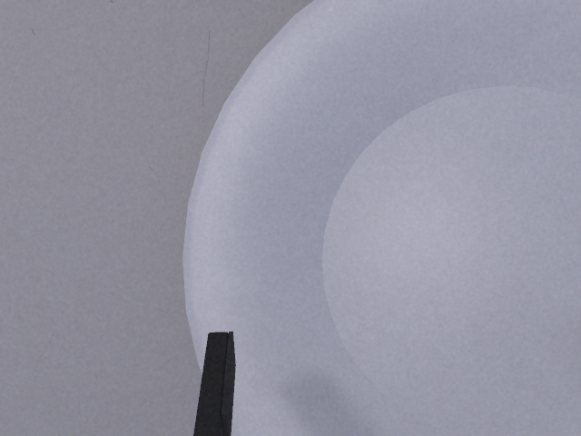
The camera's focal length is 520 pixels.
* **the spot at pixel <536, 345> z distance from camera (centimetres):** 15.2
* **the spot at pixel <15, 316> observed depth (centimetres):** 19.3
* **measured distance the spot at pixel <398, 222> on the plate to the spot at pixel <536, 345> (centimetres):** 5.3
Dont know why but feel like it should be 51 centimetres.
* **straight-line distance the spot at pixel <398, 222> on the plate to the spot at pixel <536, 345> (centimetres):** 5.3
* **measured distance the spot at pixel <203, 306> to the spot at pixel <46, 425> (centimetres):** 8.7
